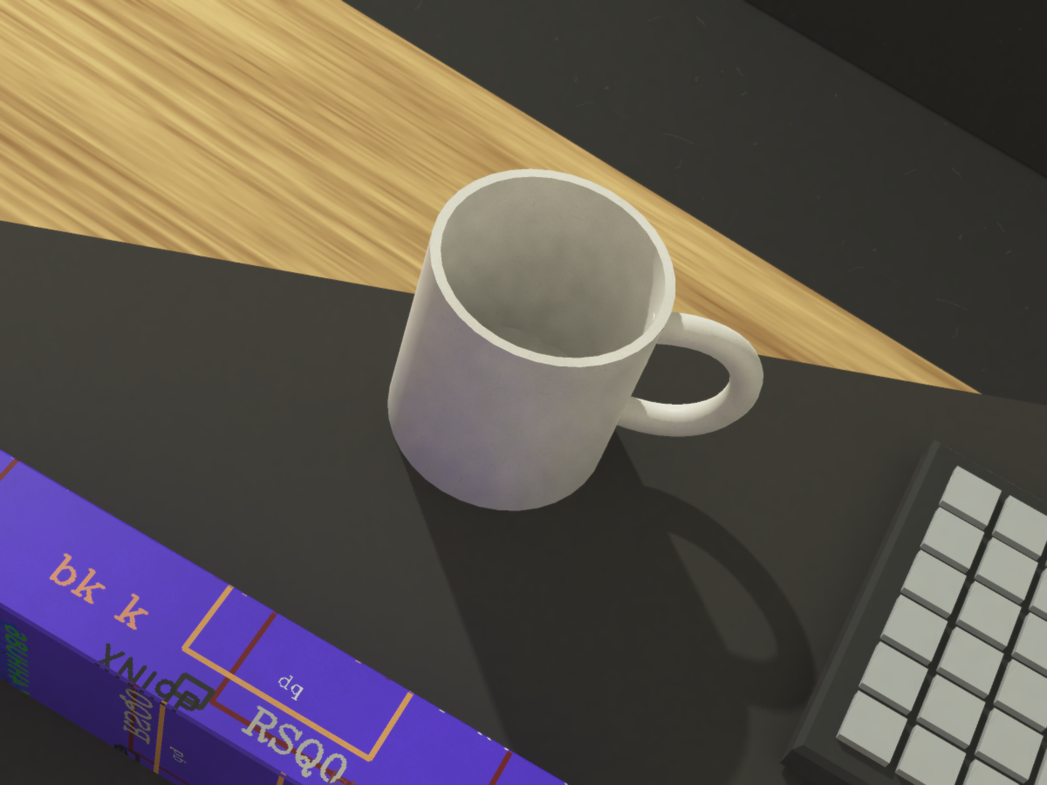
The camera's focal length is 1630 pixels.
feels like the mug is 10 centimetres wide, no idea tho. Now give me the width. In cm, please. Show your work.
Distance ≈ 48.3 cm
Edges: (388, 398), (673, 271)
Span in pixels = √((673 - 388)² + (398 - 271)²) = 312 px
Real span = distance × span in pixels / focal length = 48.3 × 312 / 1630 = 9.2 cm
